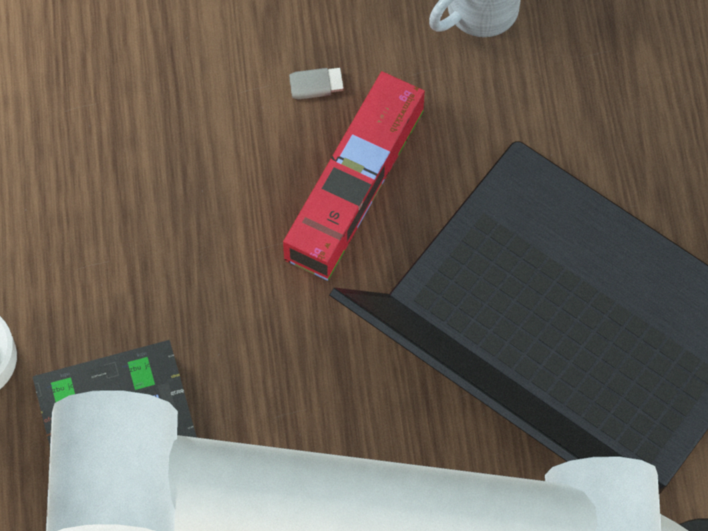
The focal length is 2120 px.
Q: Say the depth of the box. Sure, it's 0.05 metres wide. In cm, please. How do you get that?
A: Physical size = 5.0 cm (as stated)
Endpoints: (329, 161), (379, 189)
Apparent size = sqrt((379 - 329)^2 + (189 - 161)^2) = 57 px
Distance = focal length * physical size / apparent size = 2120 * 5.0 / 57 = 186.0 cm
